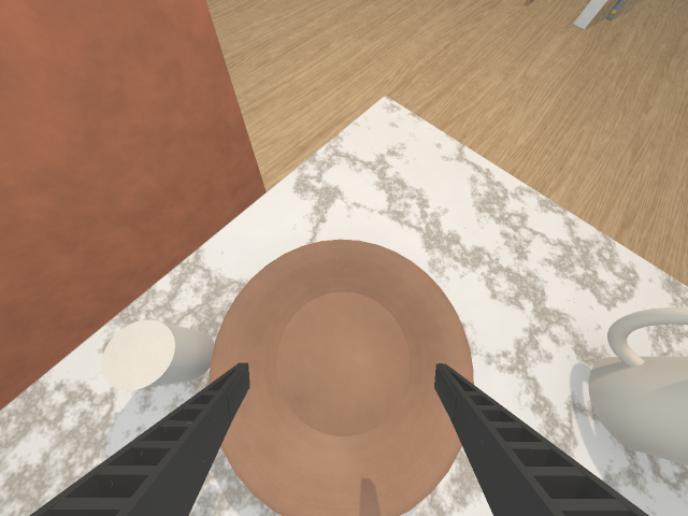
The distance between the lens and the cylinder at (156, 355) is 129 mm.
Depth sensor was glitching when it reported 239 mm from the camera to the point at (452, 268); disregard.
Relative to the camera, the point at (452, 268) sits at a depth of 226 mm.
